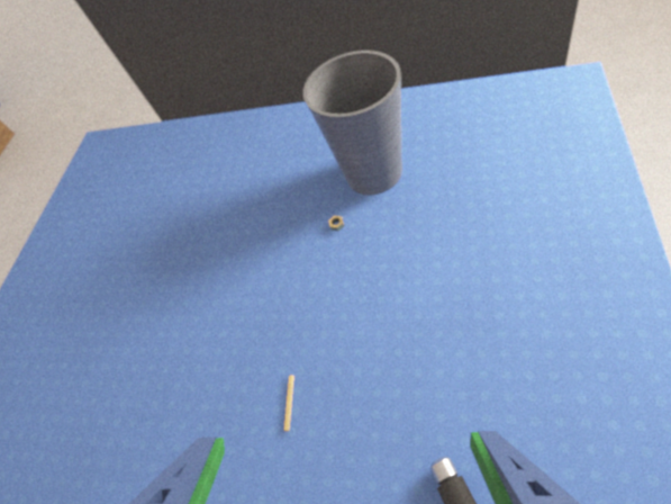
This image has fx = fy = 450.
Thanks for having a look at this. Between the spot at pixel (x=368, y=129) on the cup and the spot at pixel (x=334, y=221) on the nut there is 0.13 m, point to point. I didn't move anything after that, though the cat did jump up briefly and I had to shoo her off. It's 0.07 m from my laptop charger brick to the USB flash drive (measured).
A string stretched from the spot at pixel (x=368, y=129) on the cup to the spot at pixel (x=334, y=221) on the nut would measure 0.13 m.
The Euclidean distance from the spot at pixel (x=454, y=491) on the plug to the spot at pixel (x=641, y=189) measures 0.36 m.
